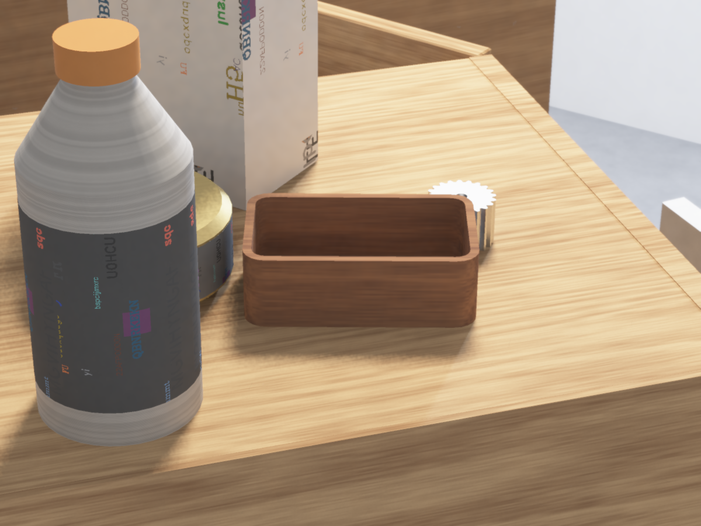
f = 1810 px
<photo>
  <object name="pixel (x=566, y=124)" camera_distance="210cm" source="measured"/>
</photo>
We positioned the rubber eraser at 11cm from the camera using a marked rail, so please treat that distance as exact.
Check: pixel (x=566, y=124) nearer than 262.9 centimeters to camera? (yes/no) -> Yes
